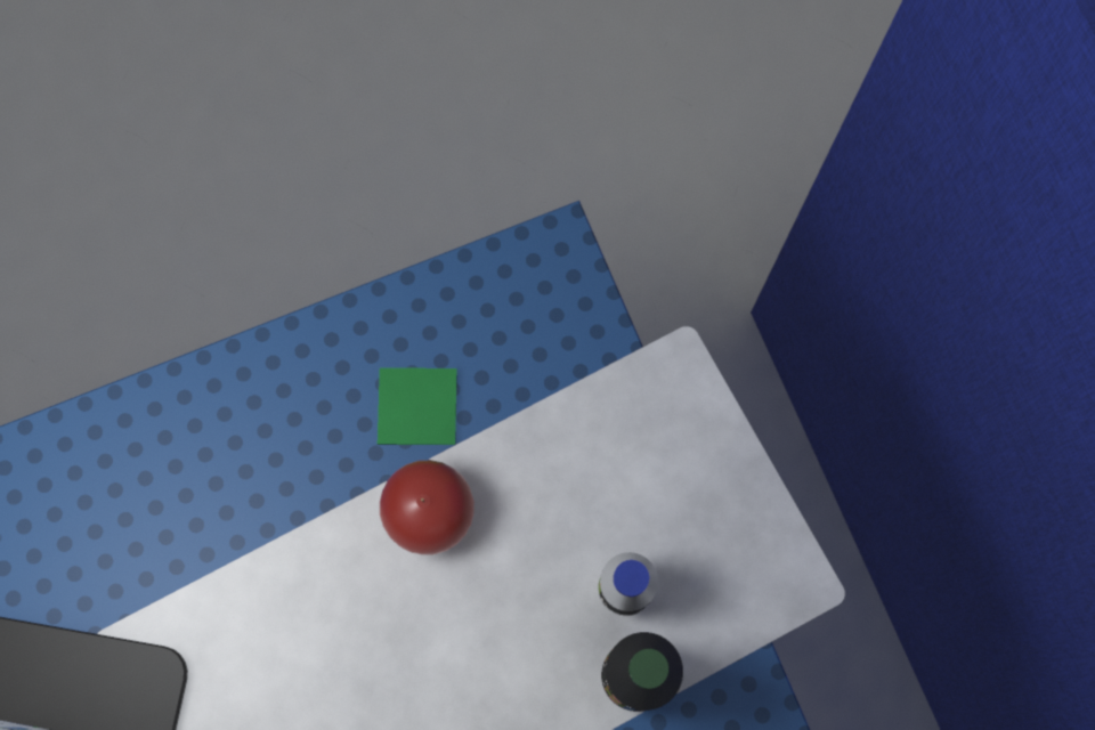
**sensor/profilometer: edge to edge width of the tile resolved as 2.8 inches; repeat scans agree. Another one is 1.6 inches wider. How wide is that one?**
4.4 inches

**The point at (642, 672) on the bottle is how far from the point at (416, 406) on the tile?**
14.3 inches

